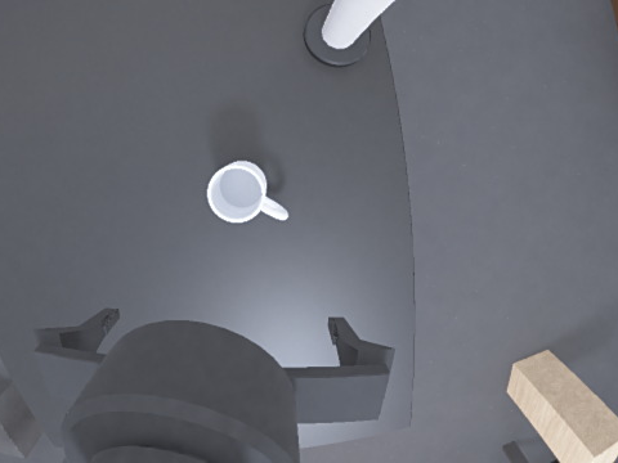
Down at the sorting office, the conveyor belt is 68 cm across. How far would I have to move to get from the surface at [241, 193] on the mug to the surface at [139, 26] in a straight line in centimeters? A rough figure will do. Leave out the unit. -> 29
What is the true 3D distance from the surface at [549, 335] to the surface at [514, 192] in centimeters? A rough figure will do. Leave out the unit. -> 83
